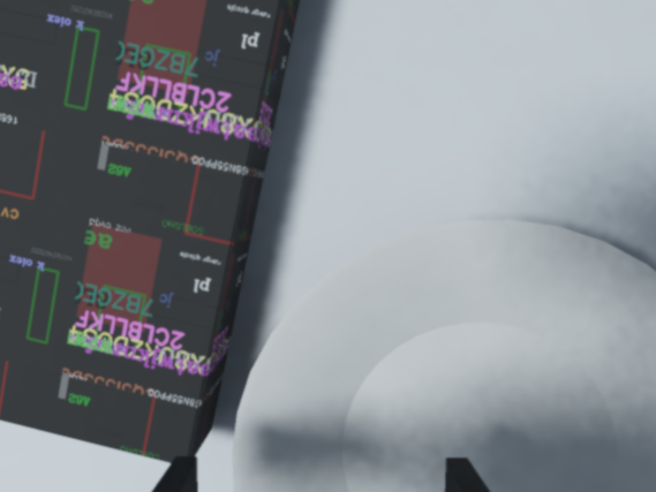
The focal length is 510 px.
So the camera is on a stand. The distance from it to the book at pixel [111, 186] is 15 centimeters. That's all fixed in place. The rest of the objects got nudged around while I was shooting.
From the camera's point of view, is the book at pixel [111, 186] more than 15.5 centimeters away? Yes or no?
No.
